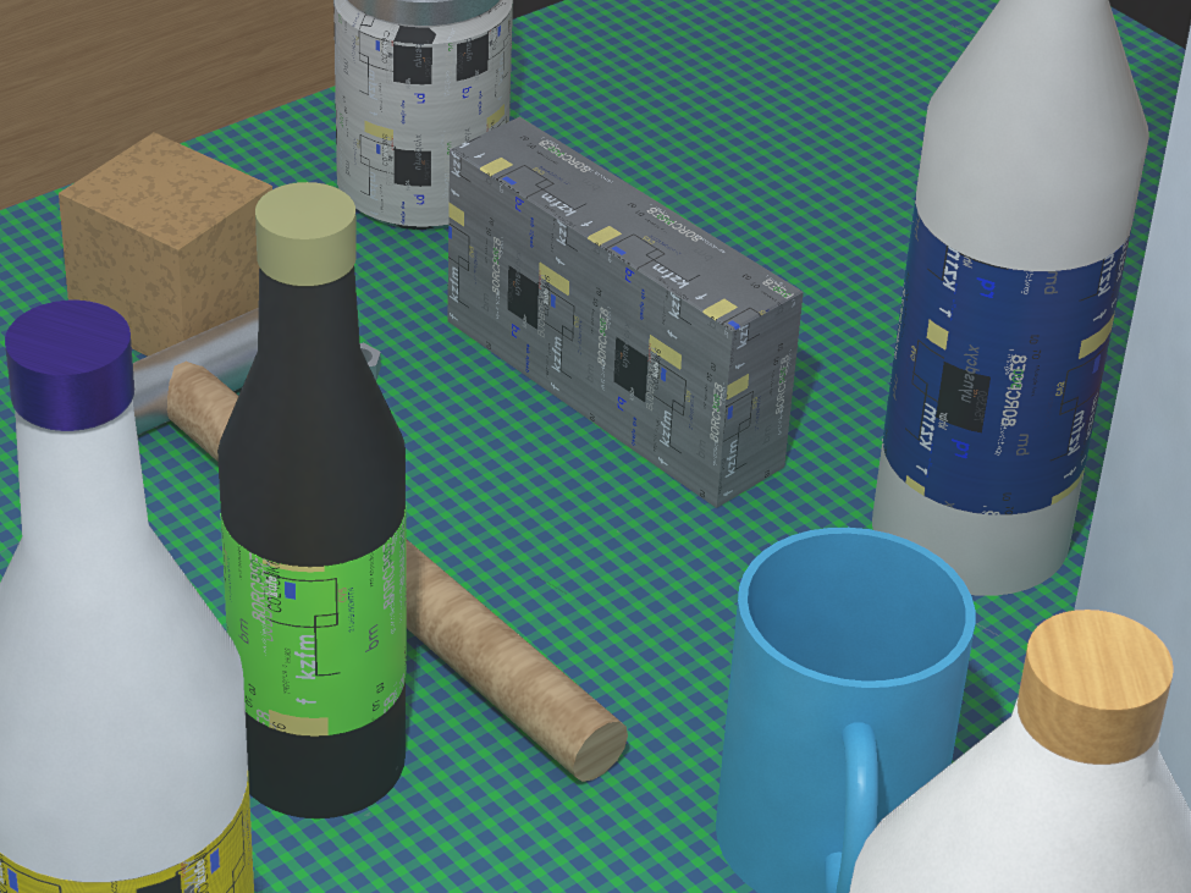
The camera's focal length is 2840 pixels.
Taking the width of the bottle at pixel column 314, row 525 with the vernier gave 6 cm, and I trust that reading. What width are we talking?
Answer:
Width-wise, the bottle at pixel column 314, row 525 comes in at 6 cm.
